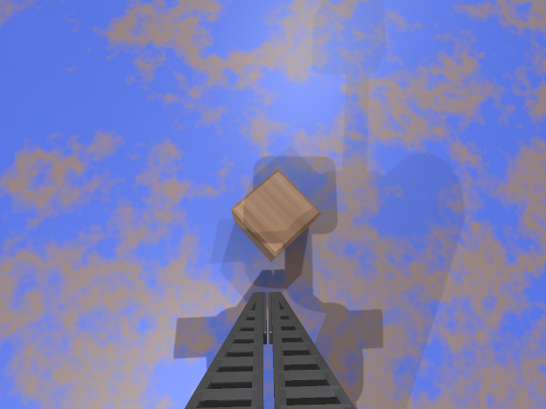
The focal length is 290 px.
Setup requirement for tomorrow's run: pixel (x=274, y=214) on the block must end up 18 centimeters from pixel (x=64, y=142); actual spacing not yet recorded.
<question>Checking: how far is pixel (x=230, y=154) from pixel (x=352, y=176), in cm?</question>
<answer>~7.7 centimeters</answer>
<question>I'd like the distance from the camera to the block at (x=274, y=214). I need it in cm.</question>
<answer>The depth is 13.7 centimeters.</answer>
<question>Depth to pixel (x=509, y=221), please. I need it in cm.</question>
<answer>Somewhere near 18 centimeters.</answer>
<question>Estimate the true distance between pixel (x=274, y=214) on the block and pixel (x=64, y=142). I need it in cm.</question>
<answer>approx 13.8 centimeters</answer>
